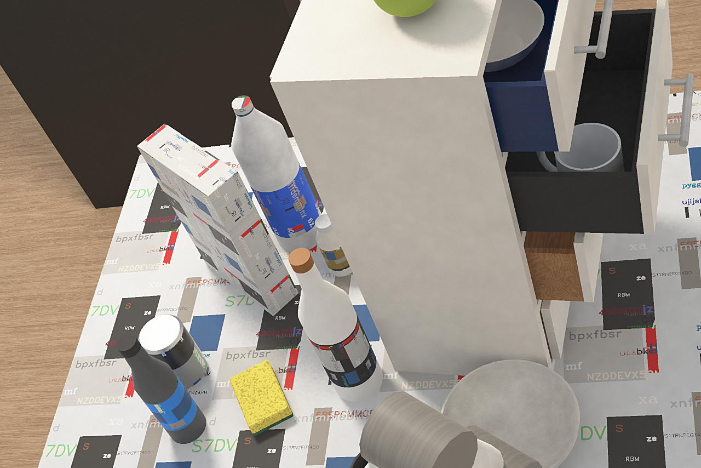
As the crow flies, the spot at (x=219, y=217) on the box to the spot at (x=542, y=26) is 56cm.
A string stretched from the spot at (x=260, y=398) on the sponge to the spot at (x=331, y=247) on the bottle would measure 26cm.
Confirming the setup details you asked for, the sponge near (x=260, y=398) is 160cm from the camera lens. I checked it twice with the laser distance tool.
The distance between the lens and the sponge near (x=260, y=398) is 160cm.
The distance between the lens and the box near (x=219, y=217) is 155cm.
